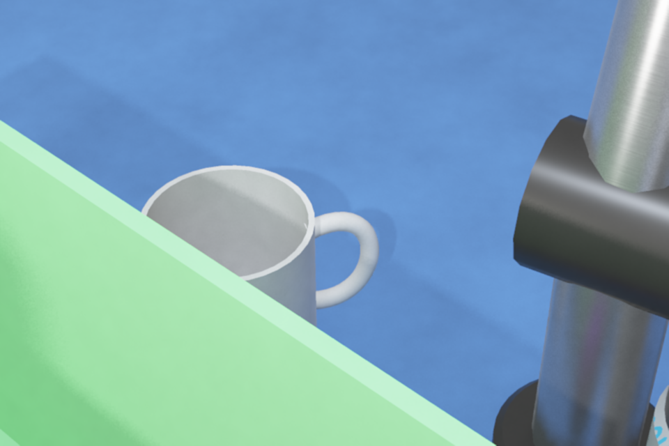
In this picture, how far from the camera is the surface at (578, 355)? ~55.3 centimeters
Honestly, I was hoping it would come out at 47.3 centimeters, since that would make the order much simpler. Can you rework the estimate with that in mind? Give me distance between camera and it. ~55.3 centimeters
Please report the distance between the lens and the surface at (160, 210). ~67.1 centimeters
